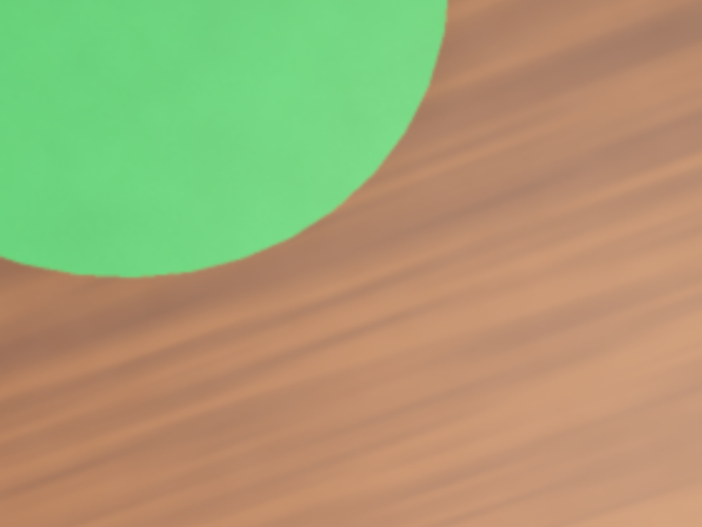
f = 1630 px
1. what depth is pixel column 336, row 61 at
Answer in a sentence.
It's roughly 0.213m from the lens.
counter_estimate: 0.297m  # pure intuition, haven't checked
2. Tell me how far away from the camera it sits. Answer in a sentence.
That's 0.213m.
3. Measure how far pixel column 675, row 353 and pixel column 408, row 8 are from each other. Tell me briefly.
Roughly 0.07m in a straight line.
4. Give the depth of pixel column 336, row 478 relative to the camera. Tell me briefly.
Approximately 0.255m.
